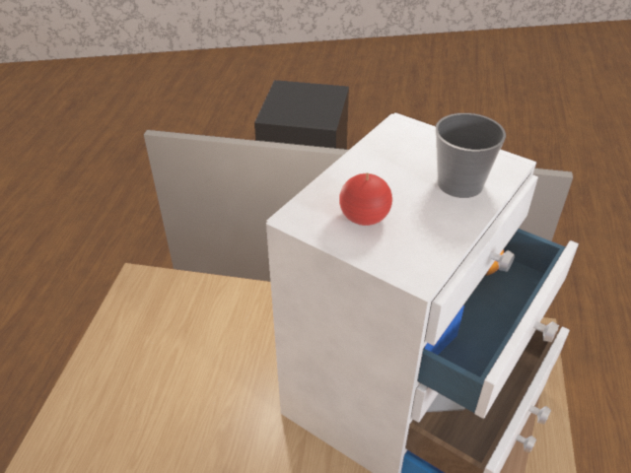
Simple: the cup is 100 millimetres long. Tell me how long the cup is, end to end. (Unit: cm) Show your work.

Real size ~ 10.0 cm, as given
There's nothing to calculate: the length is 10.0 cm.
